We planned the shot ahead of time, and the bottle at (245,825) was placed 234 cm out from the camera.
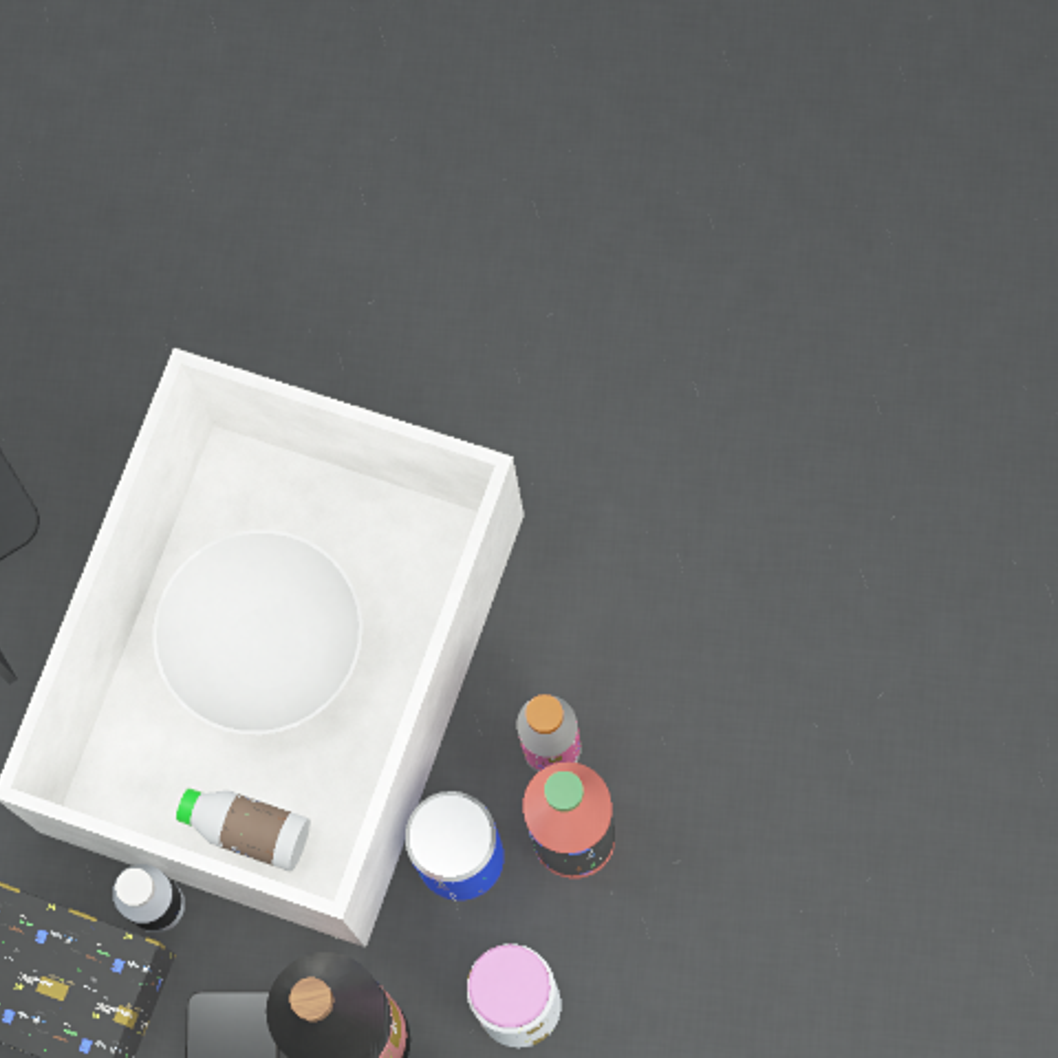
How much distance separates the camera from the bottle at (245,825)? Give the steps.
Depth = 234.0 cm (given)
So the depth is 234.0 cm.
